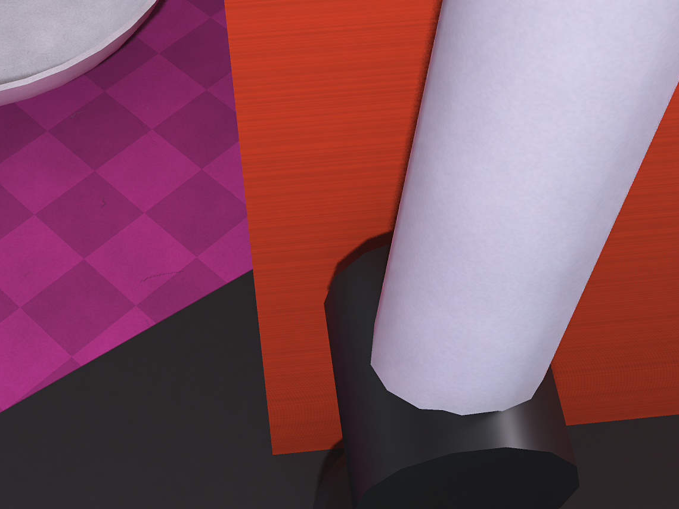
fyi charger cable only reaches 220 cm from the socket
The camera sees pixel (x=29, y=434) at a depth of 41.7 cm.
